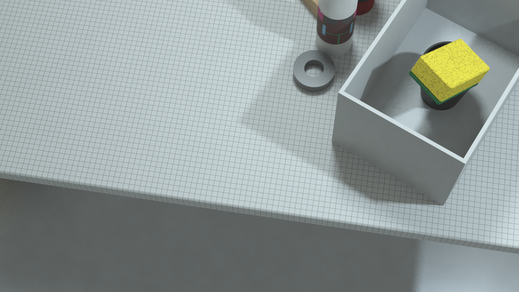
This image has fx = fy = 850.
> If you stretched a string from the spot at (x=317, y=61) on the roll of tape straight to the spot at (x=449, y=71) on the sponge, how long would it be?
0.8 feet
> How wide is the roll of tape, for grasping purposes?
0.2 feet
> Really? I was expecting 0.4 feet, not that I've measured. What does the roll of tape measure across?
0.2 feet
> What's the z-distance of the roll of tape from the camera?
4.6 feet
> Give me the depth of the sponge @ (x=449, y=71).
4 feet
